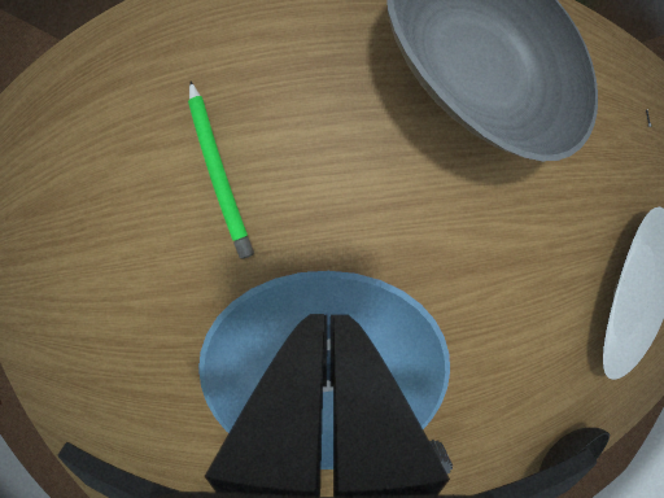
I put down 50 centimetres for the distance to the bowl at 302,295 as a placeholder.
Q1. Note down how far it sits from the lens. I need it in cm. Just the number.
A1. 13.6

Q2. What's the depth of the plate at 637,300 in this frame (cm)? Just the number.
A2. 16.4

